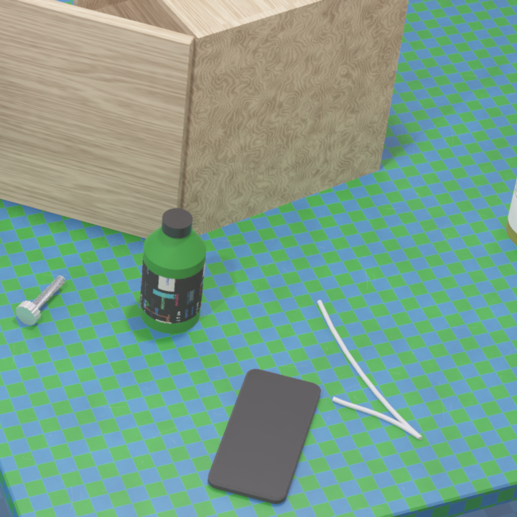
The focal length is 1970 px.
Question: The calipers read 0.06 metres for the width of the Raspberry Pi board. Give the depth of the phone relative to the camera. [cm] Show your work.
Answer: Actual span ≈ 7.7 cm
Edge pixels: (227, 423), (302, 448)
Span in the image = √((302 − 227)² + (448 − 423)²) = 79 px
Depth = focal length × actual span ÷ span in the image = 1970 × 7.7 ÷ 79 = 192.0 cm
